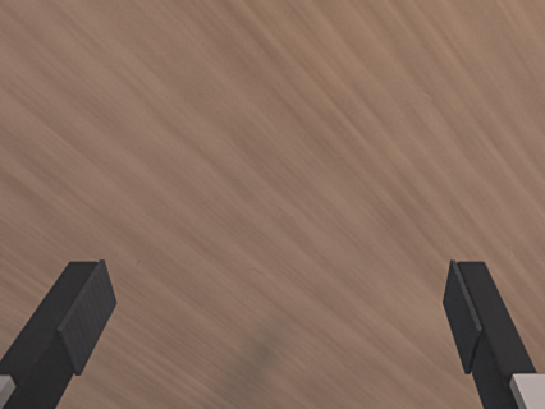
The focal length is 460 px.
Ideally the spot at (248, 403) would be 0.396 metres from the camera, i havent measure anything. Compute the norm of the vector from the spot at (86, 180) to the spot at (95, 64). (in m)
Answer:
Estimated: 0.055 metres.
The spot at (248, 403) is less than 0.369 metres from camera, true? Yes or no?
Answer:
Yes
